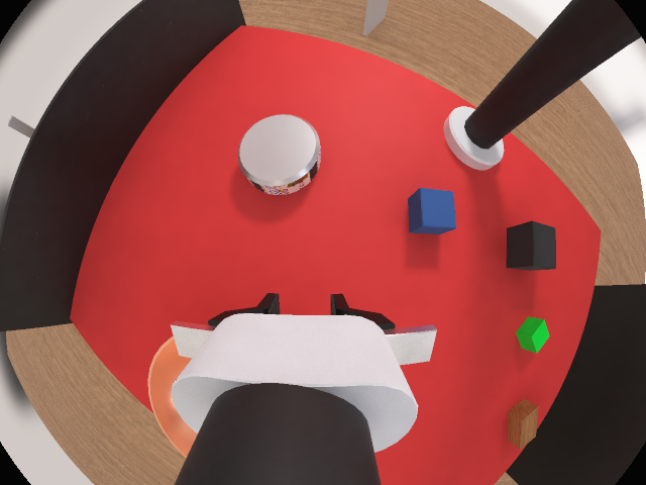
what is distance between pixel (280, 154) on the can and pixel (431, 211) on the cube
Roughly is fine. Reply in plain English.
It's about 6 inches.
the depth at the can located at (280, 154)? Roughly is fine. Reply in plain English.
8 inches, roughly.
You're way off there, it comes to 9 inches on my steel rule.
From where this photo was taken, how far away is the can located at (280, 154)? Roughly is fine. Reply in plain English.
It's 9 inches.
